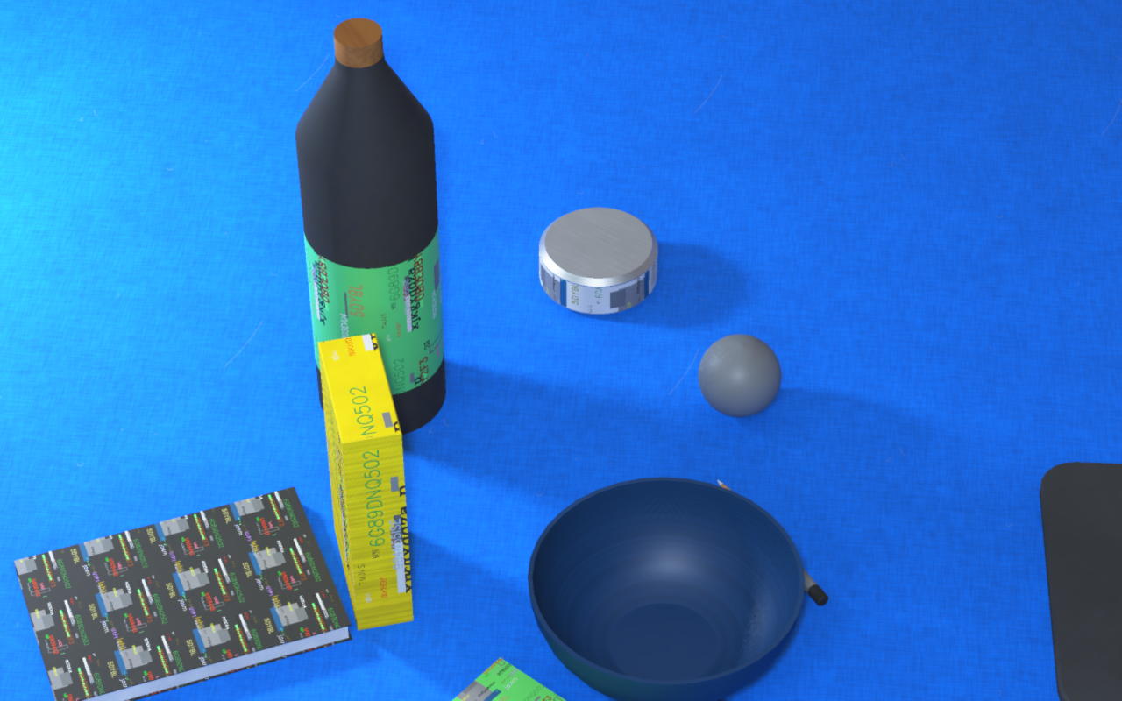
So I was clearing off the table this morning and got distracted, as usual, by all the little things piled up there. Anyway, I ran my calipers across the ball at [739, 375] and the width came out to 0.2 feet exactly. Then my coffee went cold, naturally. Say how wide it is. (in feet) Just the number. 0.2
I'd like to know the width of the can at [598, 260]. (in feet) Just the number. 0.3
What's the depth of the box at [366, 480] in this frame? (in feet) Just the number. 5.9
